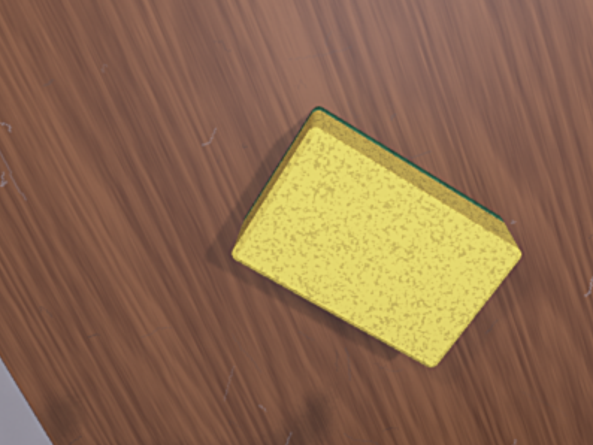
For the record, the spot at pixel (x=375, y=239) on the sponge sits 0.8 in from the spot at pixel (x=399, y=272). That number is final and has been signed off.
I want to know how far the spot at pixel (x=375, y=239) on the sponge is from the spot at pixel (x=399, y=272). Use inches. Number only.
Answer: 0.8
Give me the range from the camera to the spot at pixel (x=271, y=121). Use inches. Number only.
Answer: 14.1
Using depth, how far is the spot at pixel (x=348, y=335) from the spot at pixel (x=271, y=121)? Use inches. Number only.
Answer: 5.1
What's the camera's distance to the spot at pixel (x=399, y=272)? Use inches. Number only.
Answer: 13.1
